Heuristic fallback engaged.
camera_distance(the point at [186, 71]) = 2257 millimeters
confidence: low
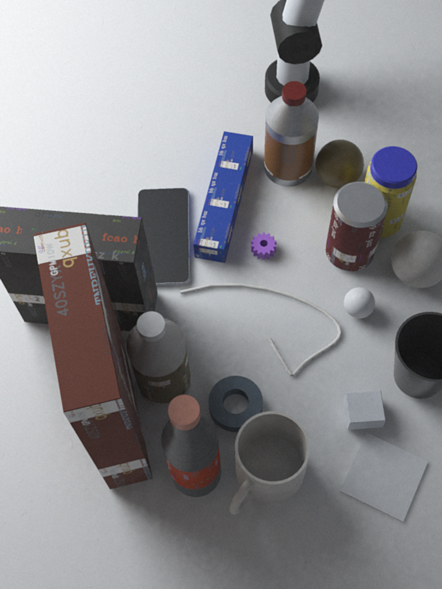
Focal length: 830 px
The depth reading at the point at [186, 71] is 1277 millimeters.
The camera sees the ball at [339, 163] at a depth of 1120 millimeters.
